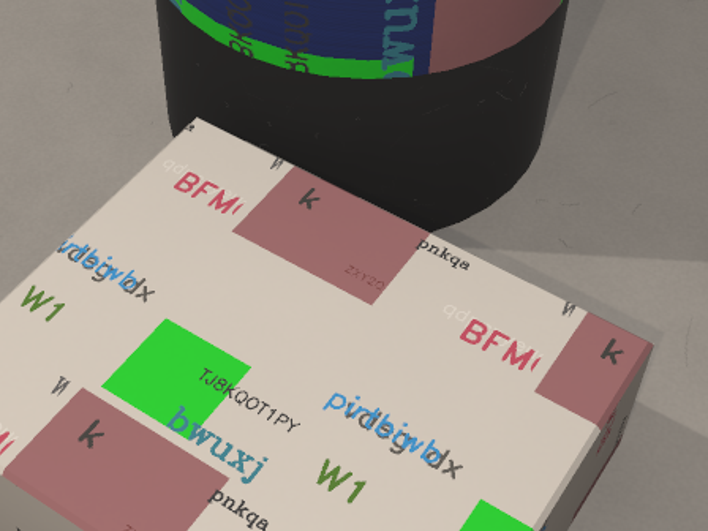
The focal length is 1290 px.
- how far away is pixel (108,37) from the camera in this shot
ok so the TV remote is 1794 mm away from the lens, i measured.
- about 270 mm
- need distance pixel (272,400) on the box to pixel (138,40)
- about 117 mm
